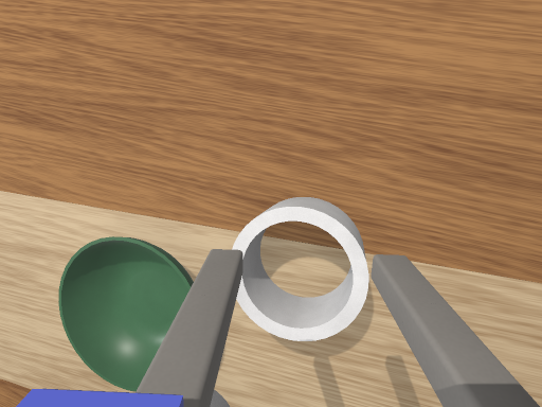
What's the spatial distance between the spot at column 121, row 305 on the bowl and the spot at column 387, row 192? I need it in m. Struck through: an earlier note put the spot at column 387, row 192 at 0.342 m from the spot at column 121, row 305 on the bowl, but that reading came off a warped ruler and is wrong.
0.269

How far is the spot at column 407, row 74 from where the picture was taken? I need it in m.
0.217

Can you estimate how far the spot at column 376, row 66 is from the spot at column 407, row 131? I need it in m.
0.052

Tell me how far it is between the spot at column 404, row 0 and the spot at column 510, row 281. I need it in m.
0.211

